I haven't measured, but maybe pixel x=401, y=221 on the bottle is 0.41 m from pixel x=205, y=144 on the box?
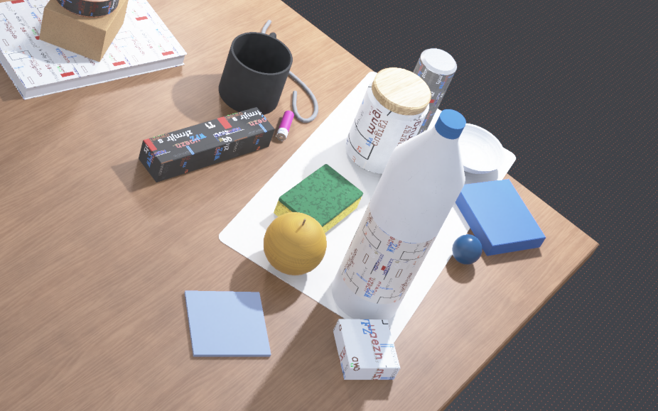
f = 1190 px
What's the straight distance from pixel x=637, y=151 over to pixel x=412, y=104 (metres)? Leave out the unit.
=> 1.74
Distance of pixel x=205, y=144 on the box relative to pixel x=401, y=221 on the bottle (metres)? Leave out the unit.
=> 0.33
